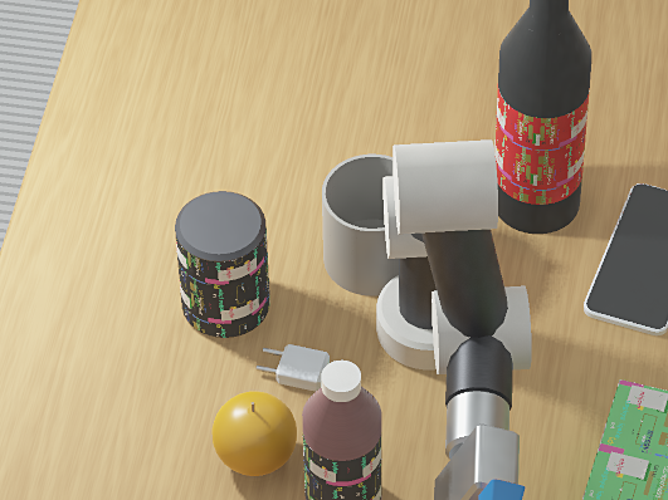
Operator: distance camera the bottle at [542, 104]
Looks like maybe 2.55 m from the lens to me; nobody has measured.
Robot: 2.35 m.
